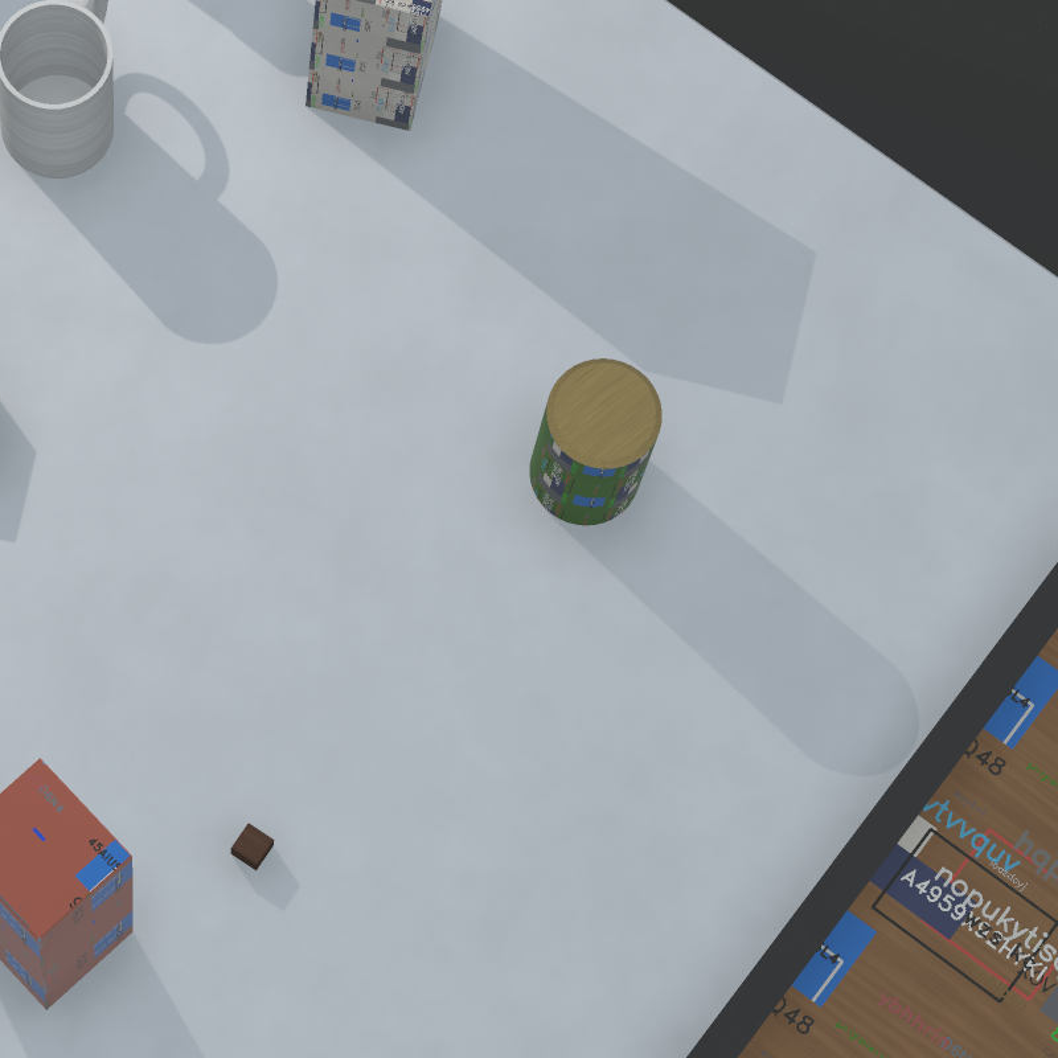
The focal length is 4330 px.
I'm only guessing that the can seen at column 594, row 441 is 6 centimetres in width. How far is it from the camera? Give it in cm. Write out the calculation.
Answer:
True span: about 6.4 cm
Edge pixels: (541, 424), (648, 460)
Span in pixels = sqrt((648 - 541)^2 + (460 - 424)^2) = 113 px
Depth = focal length * true span / span in pixels = 4330 * 6.4 / 113 = 245.2 cm
